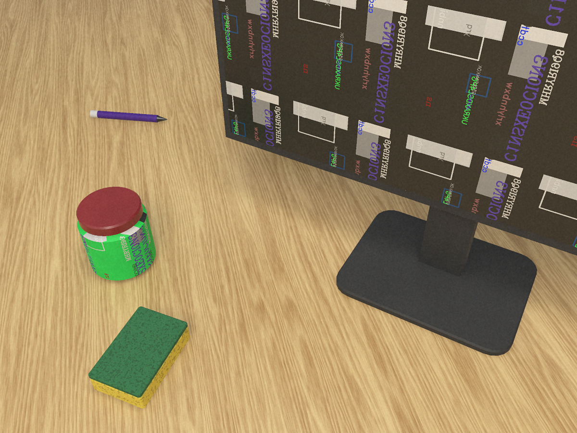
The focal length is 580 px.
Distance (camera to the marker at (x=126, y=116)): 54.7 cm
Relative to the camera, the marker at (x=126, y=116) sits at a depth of 54.7 cm.
